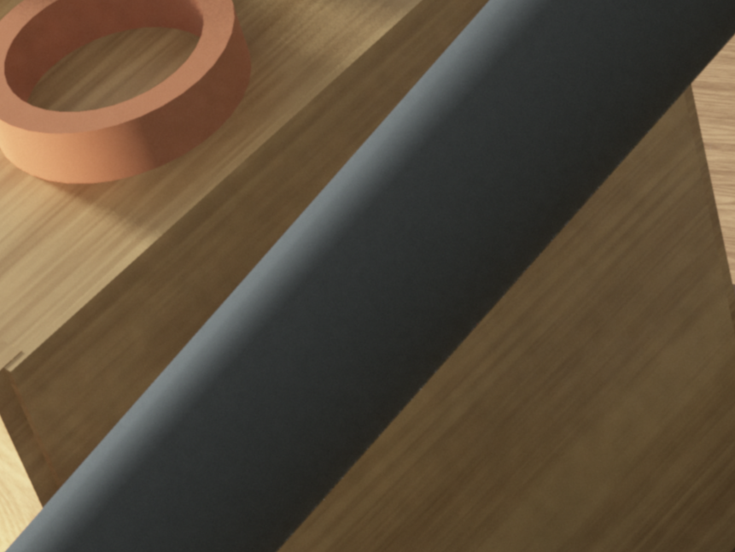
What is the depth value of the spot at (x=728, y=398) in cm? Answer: 132.3 cm
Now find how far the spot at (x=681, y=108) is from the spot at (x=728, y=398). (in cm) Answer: 17 cm
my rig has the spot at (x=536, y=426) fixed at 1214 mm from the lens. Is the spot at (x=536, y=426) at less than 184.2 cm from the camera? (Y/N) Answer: Y
